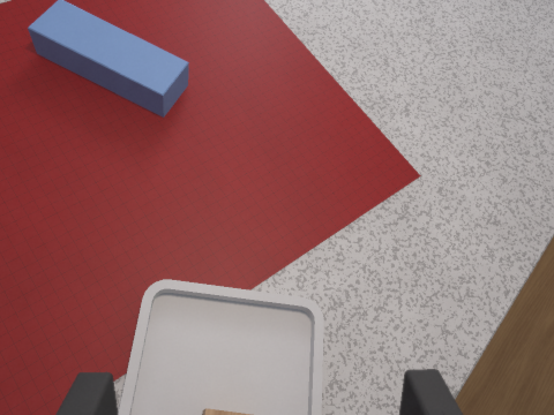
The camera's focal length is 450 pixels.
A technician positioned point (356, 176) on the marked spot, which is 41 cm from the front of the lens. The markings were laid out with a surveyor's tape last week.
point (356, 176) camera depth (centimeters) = 41
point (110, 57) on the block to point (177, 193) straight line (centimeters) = 12.8
